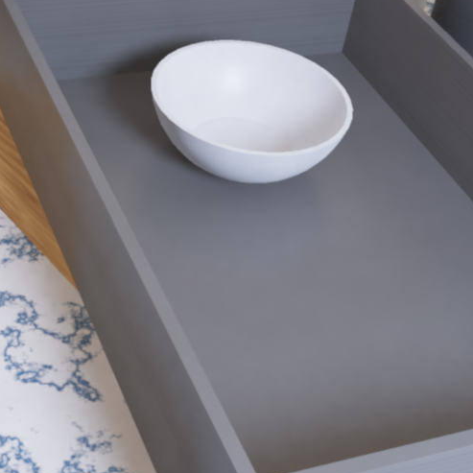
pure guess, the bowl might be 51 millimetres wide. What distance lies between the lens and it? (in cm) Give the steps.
Actual span ~ 11.8 cm
Edge pixels: (156, 111), (351, 111)
Apparent span = 351 - 156 = 195 px
Focal length ~ 1140 px
Depth = focal length * actual span / apparent span = 1140 * 11.8 / 195 = 69.0 cm
